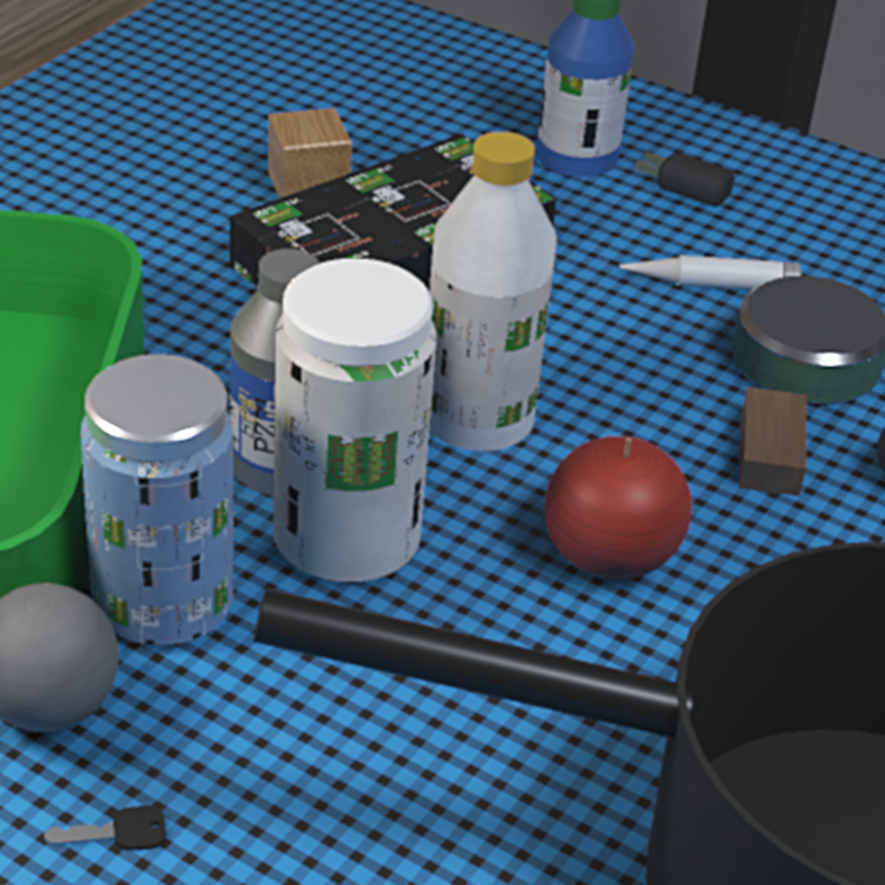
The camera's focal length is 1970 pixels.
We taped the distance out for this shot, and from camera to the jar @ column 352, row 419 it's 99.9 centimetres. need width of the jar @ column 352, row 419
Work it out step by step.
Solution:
Distance ≈ 99.9 cm (from the question)
Opposite edges: (274, 418), (428, 422)
Size in pixels = √((428 - 274)² + (422 - 418)²) = 154 px
Actual size = distance × size in pixels / focal length = 99.9 × 154 / 1970 = 7.8 cm
